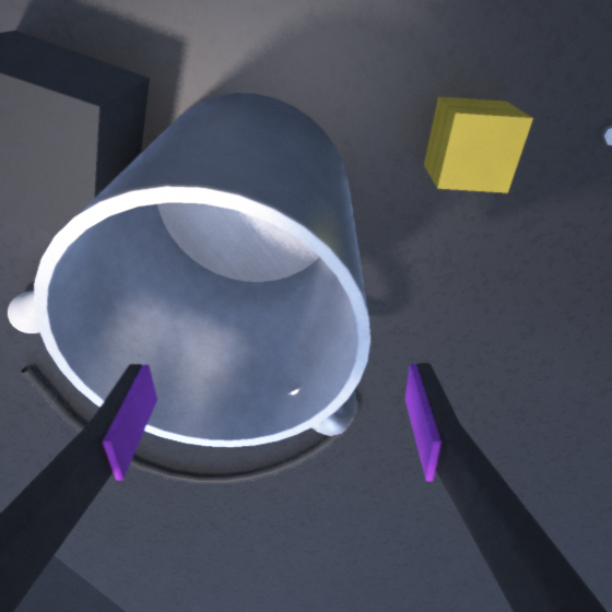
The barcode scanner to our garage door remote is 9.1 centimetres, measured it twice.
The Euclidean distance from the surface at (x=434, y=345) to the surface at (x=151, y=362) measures 15 centimetres.
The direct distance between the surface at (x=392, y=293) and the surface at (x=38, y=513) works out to 17 centimetres.
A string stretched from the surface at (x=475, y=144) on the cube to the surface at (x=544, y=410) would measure 18.6 centimetres.
